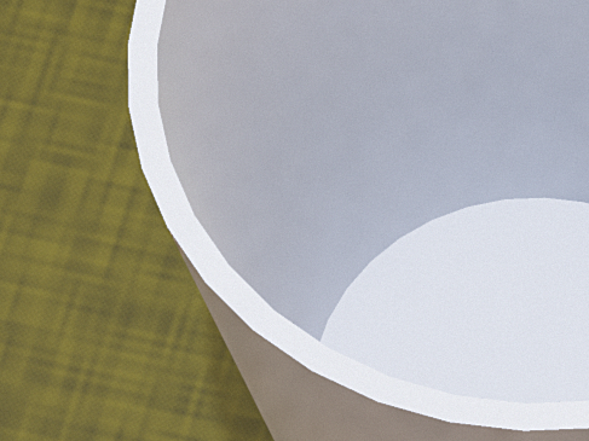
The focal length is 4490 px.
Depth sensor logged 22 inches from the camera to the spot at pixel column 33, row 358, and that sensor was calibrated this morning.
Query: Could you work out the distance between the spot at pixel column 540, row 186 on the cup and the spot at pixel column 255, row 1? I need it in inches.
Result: 2.6 inches
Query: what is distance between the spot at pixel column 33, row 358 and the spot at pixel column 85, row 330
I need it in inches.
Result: 0.3 inches
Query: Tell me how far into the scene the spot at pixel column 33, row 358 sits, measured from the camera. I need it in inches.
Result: 22 inches
